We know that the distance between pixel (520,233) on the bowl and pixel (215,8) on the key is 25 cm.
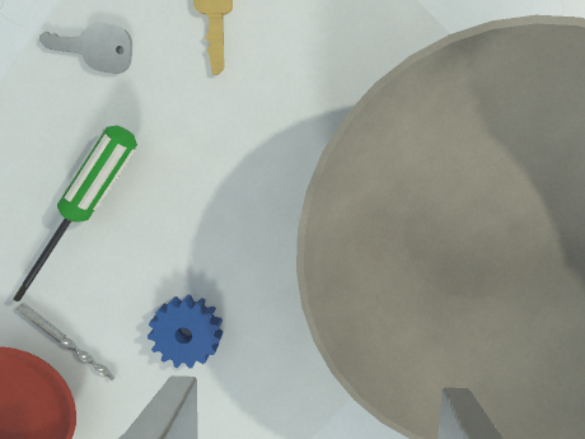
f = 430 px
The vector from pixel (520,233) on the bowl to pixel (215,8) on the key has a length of 25 cm.
